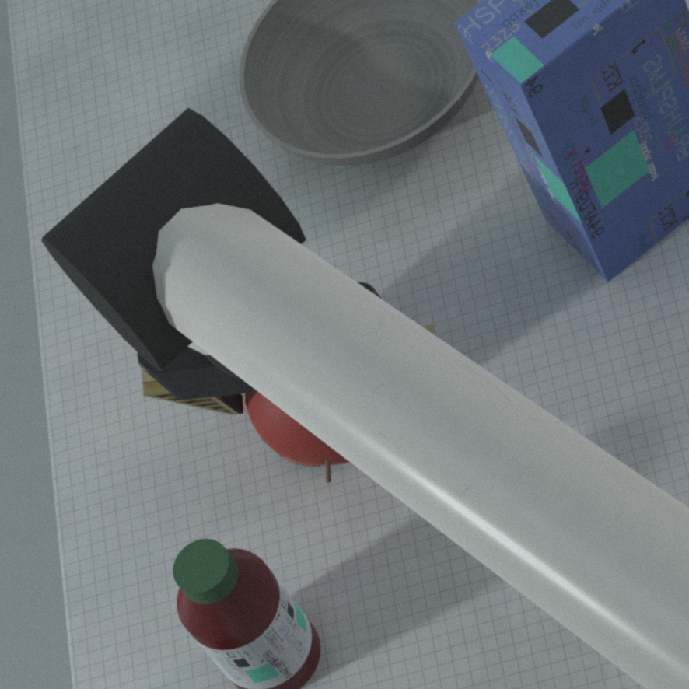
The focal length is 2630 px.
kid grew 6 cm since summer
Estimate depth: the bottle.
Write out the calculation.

True span ≈ 5.1 cm
Endpoints: (203, 649), (282, 585)
Span in the image = √((282 − 203)² + (649 − 585)²) = 102 px
Distance from the camera = focal length × true span / span in the image = 2630 × 5.1 / 102 = 131.5 cm
